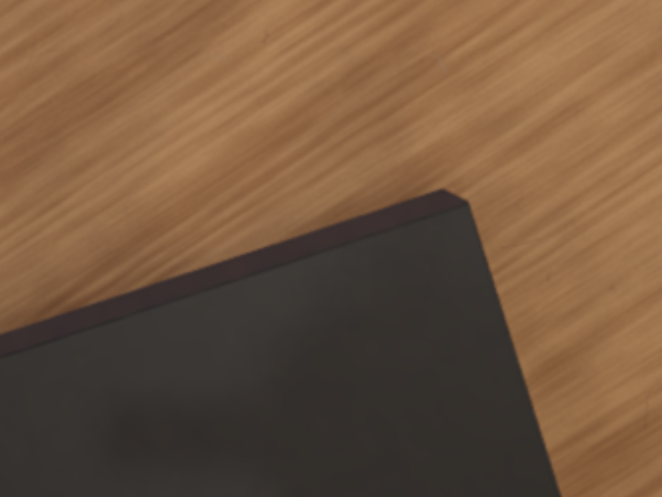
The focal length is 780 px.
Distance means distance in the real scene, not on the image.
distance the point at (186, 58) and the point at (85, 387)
Roughly 0.099 m.

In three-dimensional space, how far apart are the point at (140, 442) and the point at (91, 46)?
Roughly 0.116 m.

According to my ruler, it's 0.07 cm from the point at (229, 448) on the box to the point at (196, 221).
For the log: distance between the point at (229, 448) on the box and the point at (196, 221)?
That 0.07 cm doesn't fit this picture. I'd estimate 0.07 m.

